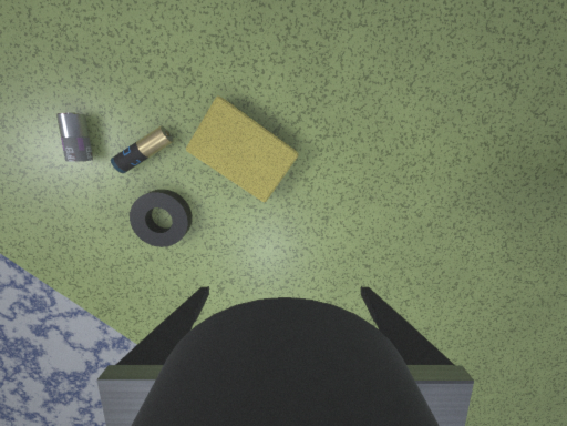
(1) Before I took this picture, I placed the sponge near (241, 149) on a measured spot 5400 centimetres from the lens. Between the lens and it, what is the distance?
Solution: Roughly 30 centimetres. The 5400 centimetres figure must have the wrong number or unit.
